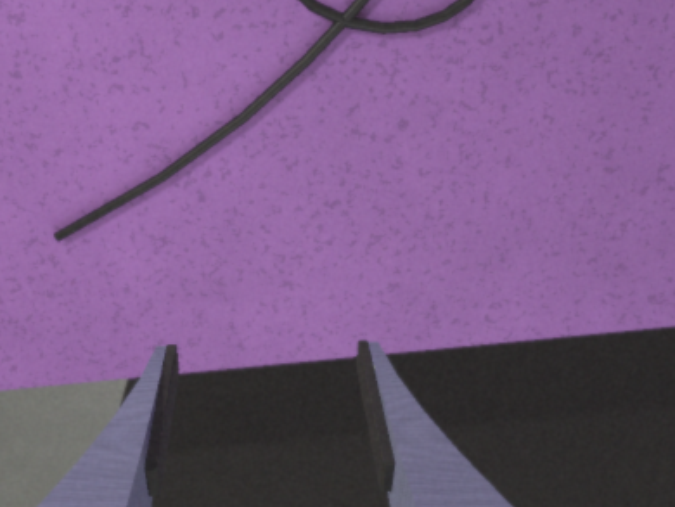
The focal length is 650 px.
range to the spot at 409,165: 332 millimetres
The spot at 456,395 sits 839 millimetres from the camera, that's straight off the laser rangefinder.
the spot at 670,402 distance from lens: 812 millimetres
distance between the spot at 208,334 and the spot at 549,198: 202 millimetres
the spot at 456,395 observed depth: 839 millimetres
